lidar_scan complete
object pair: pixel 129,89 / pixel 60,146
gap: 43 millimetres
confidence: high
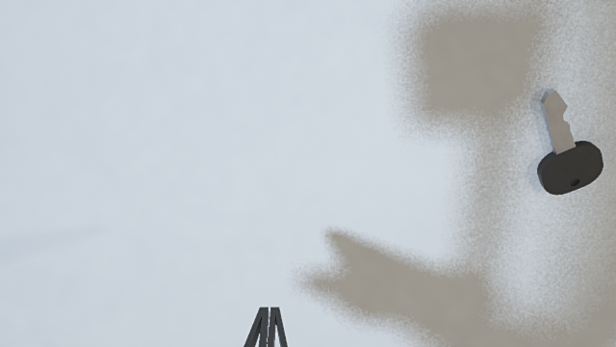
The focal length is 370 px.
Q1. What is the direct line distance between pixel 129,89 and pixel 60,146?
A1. 43 millimetres

